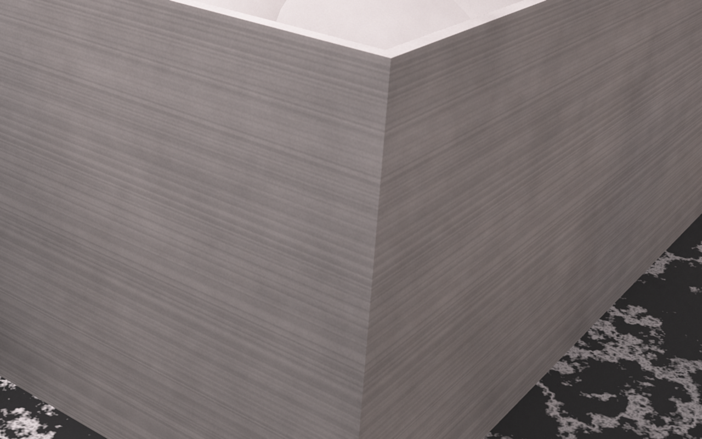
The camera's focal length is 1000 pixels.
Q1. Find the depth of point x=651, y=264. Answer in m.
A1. Approximately 0.679 metres

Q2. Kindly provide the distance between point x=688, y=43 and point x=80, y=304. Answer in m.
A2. Approximately 0.376 metres

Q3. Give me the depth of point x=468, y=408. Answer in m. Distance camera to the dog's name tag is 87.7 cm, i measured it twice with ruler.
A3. Approximately 0.468 metres

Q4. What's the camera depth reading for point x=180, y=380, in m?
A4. Approximately 0.431 metres

